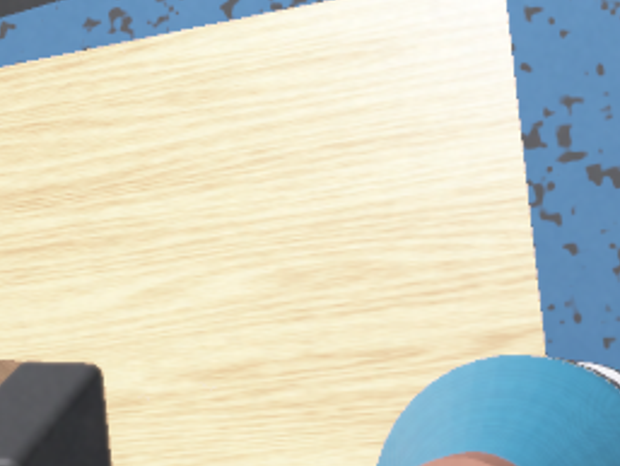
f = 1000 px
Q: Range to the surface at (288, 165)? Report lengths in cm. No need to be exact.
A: ~39 cm
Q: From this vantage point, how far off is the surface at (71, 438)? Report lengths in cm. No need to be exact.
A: ~11 cm
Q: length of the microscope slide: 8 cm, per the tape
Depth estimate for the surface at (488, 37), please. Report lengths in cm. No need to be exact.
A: ~36 cm
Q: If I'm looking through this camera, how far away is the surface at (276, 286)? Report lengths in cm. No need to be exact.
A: ~38 cm
